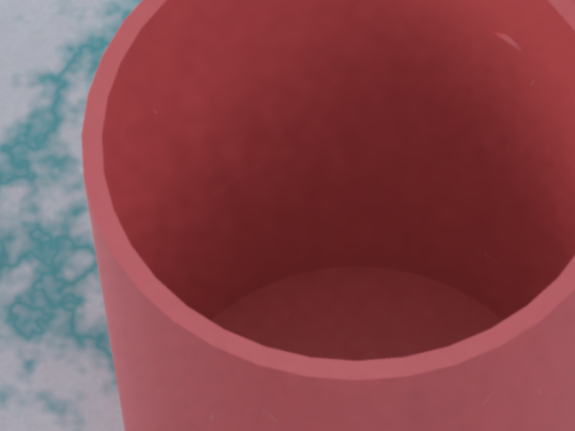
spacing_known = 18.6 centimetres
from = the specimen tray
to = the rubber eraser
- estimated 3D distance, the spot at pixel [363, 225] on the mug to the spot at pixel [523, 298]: 3.2 centimetres
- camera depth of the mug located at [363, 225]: 50.6 centimetres
